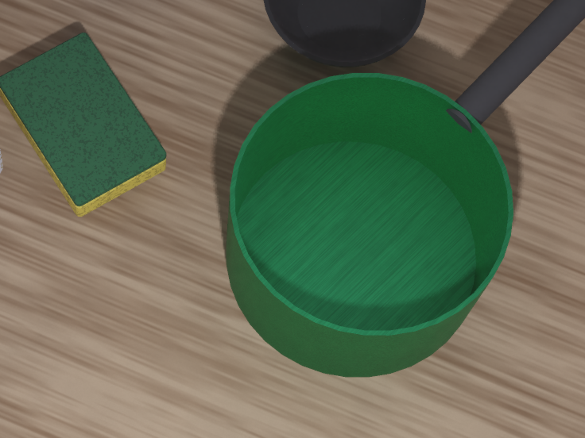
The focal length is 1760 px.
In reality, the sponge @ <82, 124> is 7.1cm wide.
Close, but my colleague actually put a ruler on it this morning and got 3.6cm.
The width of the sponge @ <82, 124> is 3.6cm.
